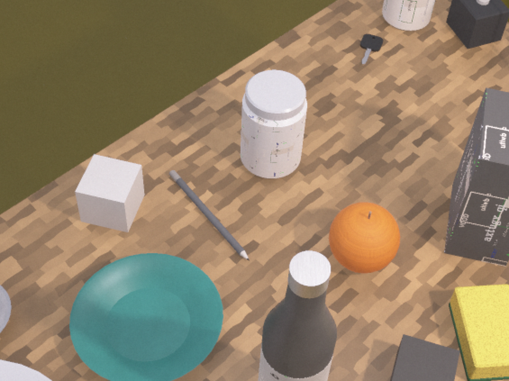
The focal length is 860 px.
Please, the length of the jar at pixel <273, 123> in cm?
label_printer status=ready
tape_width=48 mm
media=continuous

12.1 centimetres.

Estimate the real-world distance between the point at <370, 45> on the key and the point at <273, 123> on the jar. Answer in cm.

27.7 centimetres.

